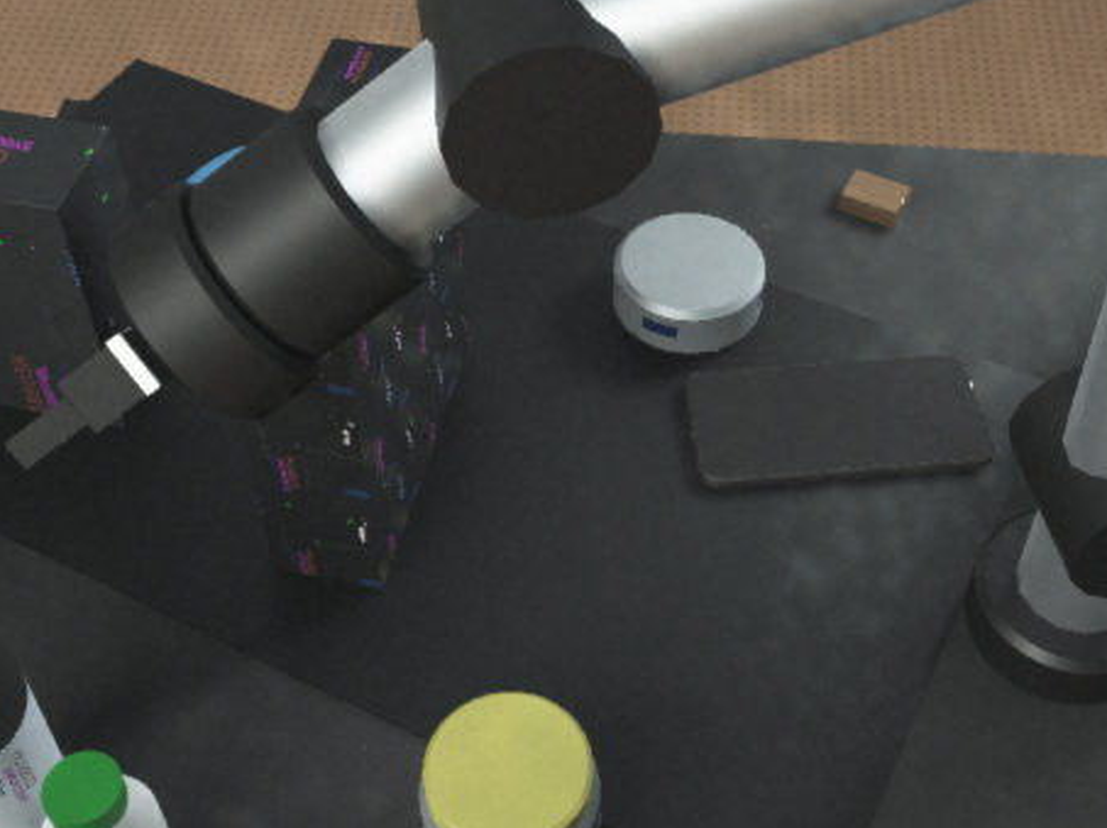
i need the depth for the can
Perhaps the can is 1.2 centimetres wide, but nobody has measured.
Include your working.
Physical span ≈ 8.2 cm
Edges: (614, 283), (763, 283)
Apparent span = 763 - 614 = 149 px
Focal length ≈ 1630 px
Distance from the camera = focal length × physical span / apparent span = 1630 × 8.2 / 149 = 89.7 cm
